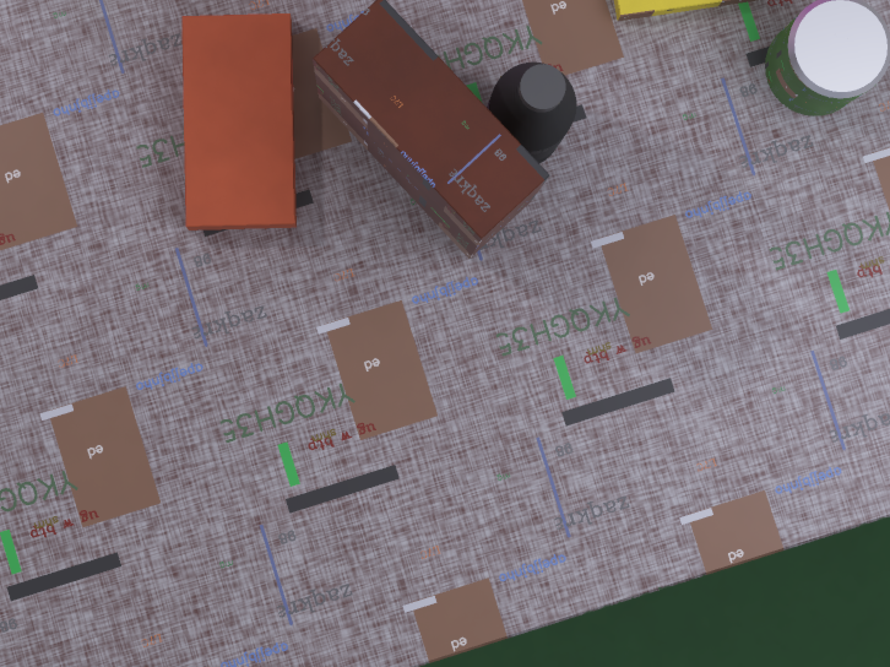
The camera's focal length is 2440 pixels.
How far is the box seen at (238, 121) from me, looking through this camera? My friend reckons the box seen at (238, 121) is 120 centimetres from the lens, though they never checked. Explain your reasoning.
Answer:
True size ~ 8.0 cm
Edge pixels: (184, 123), (293, 120)
Size in the image = sqrt((293 - 184)**2 + (123 - 120)**2) = 109 px
Distance = focal length * true size / size in the image = 2440 * 8.0 / 109 = 179.1 cm
